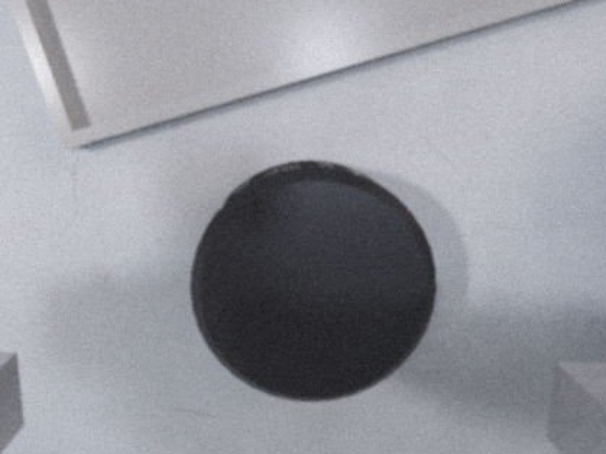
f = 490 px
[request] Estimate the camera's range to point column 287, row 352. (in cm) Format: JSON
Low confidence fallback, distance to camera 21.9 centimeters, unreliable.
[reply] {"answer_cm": 17.2}
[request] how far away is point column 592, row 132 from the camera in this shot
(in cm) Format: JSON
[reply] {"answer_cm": 19.6}
